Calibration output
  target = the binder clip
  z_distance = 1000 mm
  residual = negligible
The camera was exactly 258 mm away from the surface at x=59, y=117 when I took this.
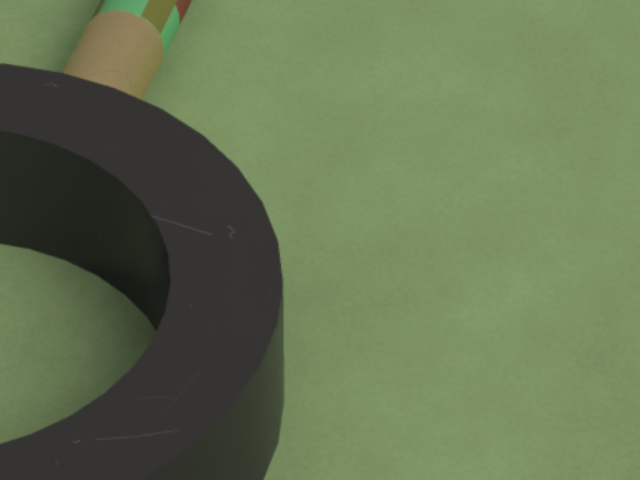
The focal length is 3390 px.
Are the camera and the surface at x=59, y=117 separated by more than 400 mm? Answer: No
